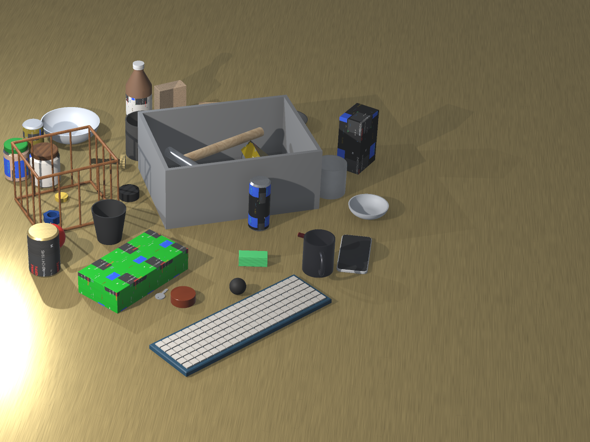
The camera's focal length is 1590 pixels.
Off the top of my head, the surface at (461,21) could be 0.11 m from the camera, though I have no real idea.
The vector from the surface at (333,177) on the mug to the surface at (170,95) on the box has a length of 0.59 m.
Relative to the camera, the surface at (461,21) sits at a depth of 4.99 m.
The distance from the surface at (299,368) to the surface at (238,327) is 0.18 m.
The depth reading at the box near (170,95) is 4.35 m.
